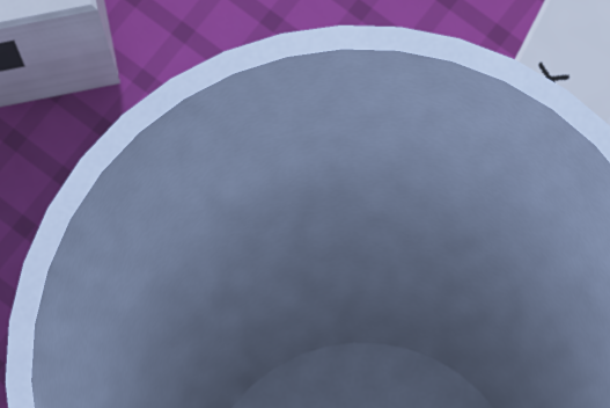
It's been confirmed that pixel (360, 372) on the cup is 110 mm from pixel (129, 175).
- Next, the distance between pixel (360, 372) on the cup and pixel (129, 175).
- 110 mm
